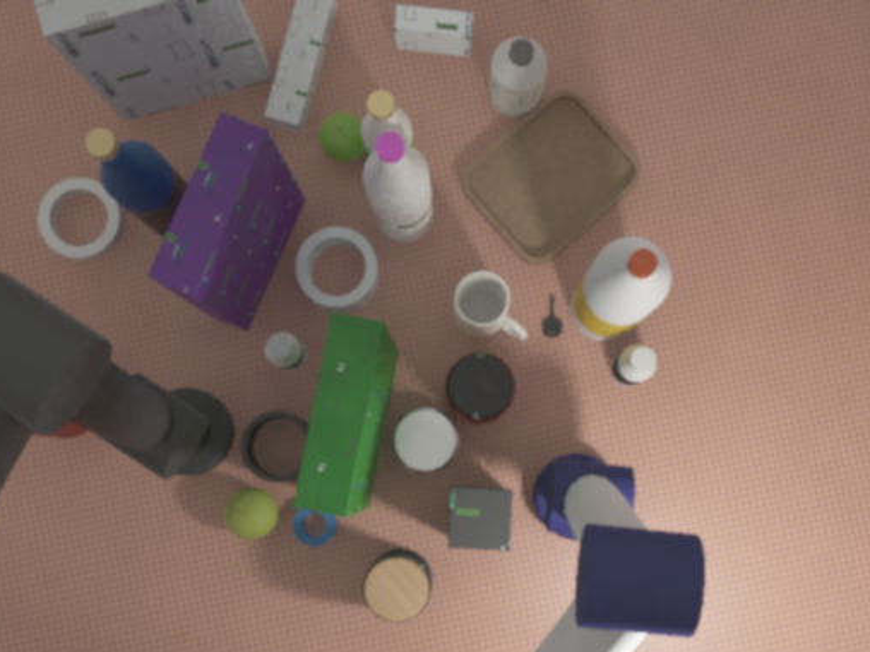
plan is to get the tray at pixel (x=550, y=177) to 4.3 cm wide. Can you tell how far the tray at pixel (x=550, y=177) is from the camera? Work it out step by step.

True size ≈ 20.3 cm
Opposite edges: (493, 226), (609, 127)
Apparent size = √((609 - 493)² + (226 - 127)²) = 153 px
Focal length ≈ 1080 px
Distance from the camera = focal length · true size / apparent size = 1080 · 20.3 / 153 = 143.3 cm
